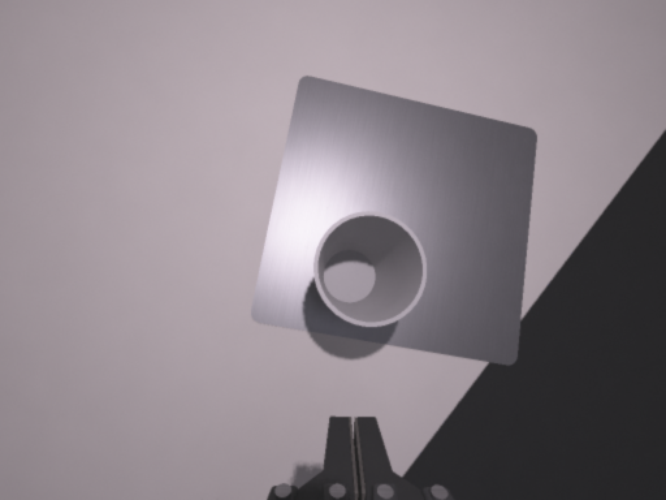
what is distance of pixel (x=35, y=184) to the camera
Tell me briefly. 31.5 centimetres.
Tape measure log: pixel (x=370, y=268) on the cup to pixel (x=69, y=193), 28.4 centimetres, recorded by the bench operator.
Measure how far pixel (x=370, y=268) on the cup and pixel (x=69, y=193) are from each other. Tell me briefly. Using the given value, 28.4 centimetres.
